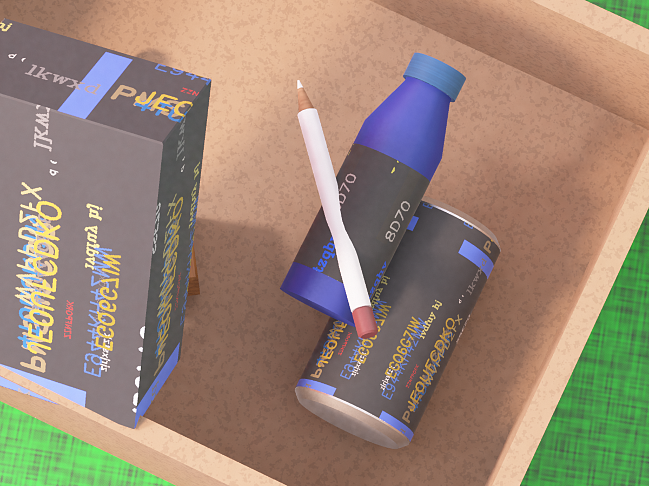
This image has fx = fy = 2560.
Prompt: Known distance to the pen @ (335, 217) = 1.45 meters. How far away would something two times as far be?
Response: 2.9 meters

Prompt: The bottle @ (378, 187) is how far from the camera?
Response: 1.45 meters

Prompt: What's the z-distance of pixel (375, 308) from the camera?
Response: 1.48 meters

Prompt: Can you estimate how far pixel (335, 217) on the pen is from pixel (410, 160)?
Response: 0.05 meters

